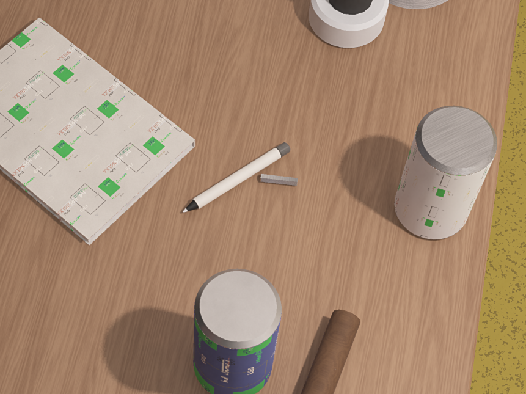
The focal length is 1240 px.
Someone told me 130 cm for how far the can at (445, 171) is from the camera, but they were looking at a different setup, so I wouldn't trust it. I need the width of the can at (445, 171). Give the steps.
Distance ≈ 101.5 cm
Edges: (407, 157), (480, 188)
Size in pixels = √((480 − 407)² + (188 − 157)²) = 79 px
Real size = distance × size in pixels ÷ focal length = 101.5 × 79 ÷ 1240 = 6.5 cm
